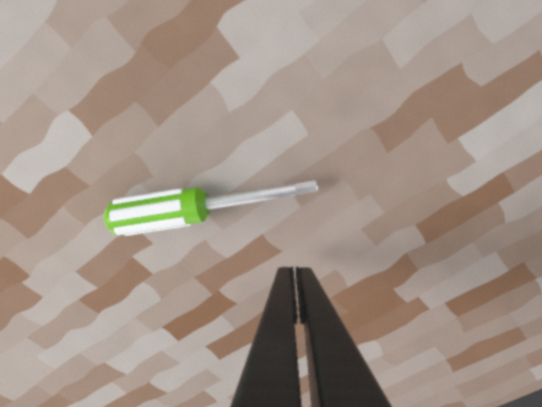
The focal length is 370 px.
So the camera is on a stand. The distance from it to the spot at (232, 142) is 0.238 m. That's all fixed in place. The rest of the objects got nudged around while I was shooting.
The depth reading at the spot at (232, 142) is 0.238 m.
